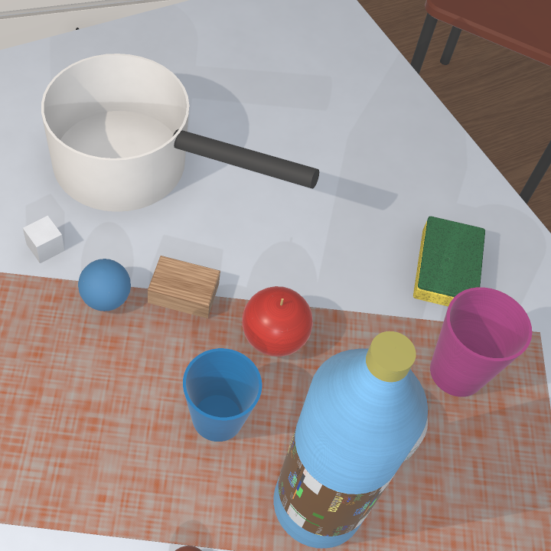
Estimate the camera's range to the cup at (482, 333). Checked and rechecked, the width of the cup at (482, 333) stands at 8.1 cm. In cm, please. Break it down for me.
Actual span = 8.1 cm (from the question)
Edges: (447, 308), (500, 371)
Apparent span = sqrt((500 - 447)**2 + (371 - 308)**2) = 82 px
Focal length ~ 830 px
Depth = focal length * actual span / apparent span = 830 * 8.1 / 82 = 82.0 cm
